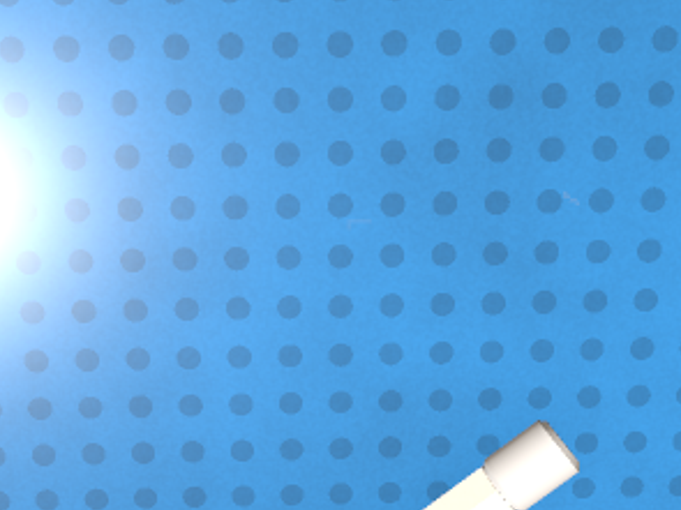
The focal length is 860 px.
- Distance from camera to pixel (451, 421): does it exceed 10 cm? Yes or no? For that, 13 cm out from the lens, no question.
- yes
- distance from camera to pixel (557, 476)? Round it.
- The depth is 12 cm.
